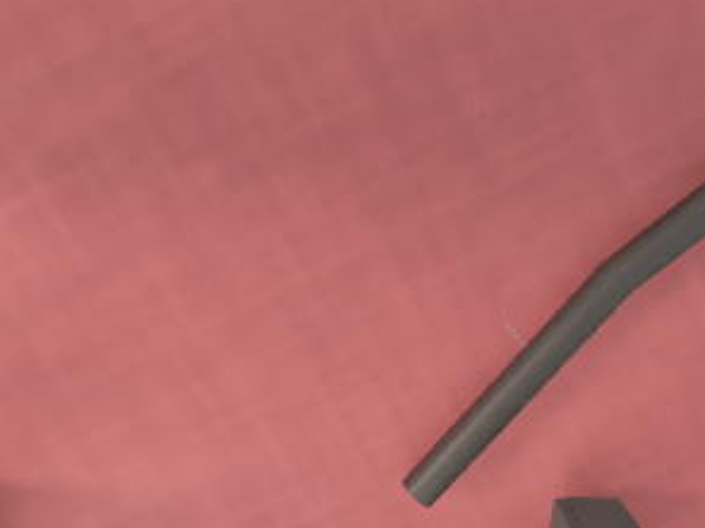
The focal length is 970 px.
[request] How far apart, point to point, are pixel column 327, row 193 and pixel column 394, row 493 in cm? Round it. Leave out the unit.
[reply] 5
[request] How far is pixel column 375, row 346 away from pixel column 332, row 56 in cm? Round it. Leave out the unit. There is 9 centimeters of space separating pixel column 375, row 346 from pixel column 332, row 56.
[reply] 9
